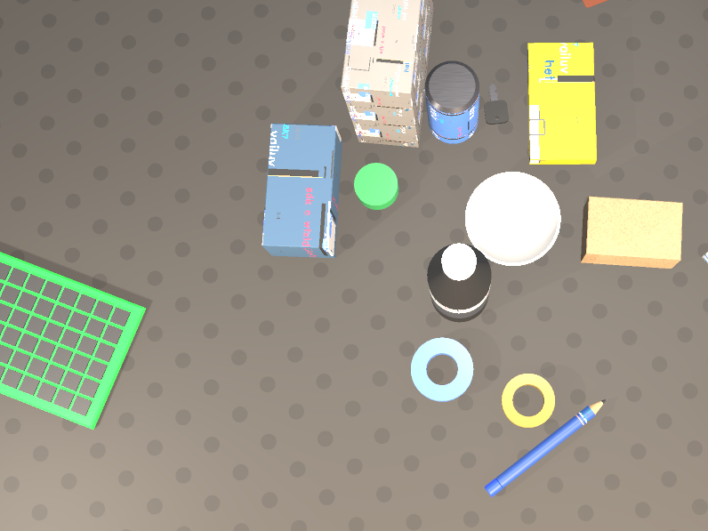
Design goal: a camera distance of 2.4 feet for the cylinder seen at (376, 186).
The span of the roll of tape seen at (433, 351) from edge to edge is 0.2 feet.
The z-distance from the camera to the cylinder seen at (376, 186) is 4.5 feet.
